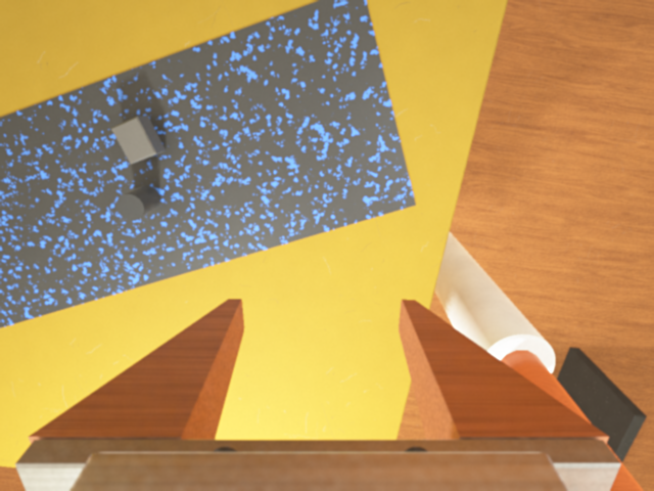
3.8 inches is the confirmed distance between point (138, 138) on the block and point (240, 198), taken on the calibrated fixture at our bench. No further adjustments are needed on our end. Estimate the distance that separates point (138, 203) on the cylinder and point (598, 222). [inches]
Straight line: 44.6 inches.
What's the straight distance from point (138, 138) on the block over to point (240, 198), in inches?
It's 3.8 inches, as stated.
